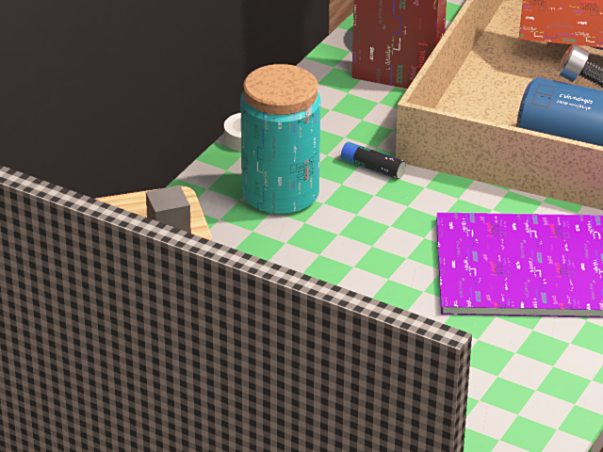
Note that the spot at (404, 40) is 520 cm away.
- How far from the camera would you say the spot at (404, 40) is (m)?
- 5.2 metres
